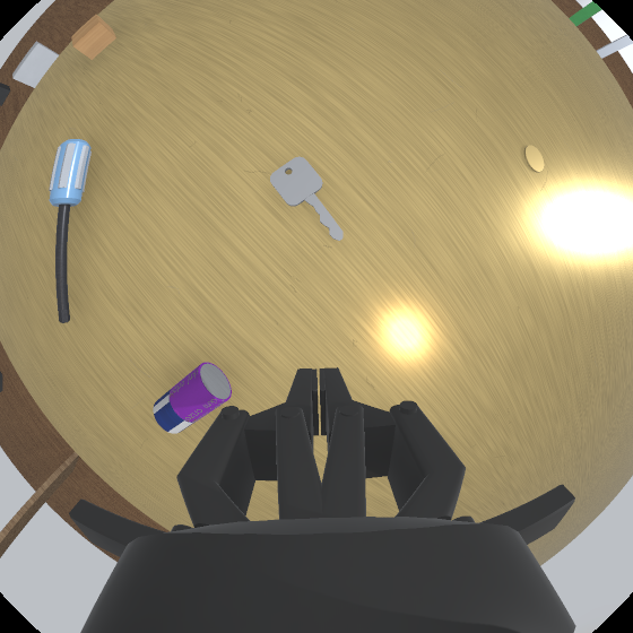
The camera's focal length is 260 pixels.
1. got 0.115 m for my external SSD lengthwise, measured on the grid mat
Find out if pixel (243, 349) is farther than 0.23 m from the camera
No
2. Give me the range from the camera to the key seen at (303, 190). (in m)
About 0.125 m
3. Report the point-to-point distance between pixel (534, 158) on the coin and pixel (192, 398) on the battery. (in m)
About 0.274 m
